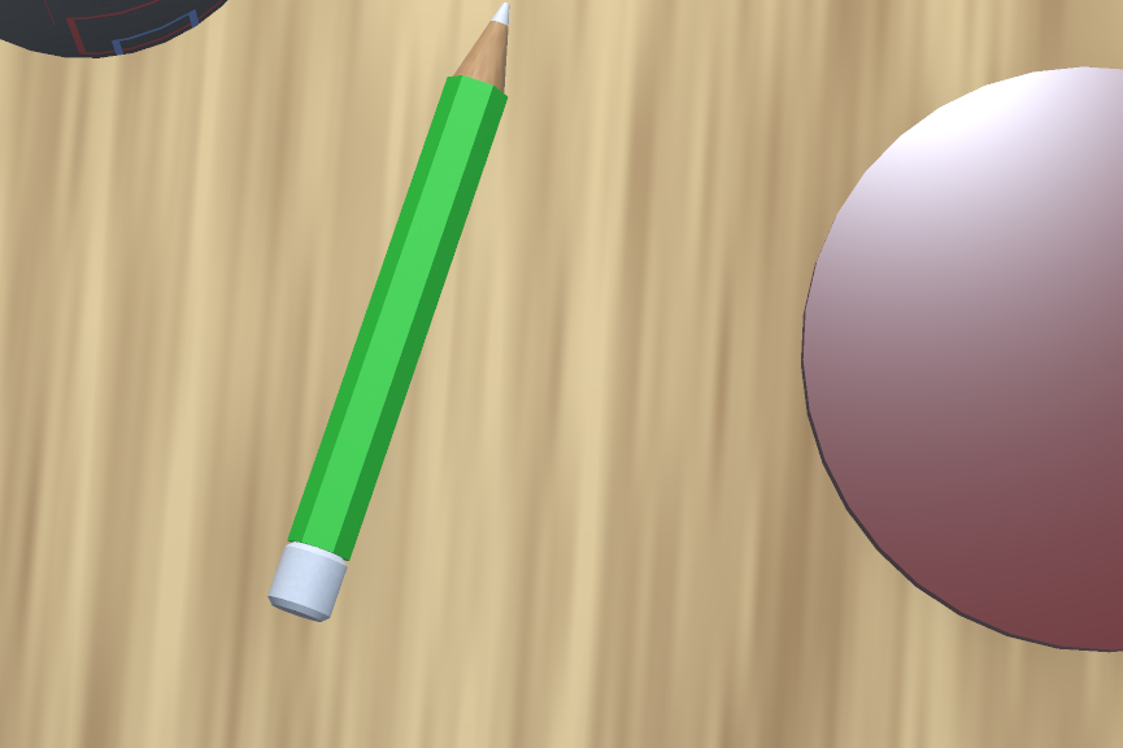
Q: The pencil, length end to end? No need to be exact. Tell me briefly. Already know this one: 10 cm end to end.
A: 10 cm end to end.
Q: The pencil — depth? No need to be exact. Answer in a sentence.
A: That's 57 cm.
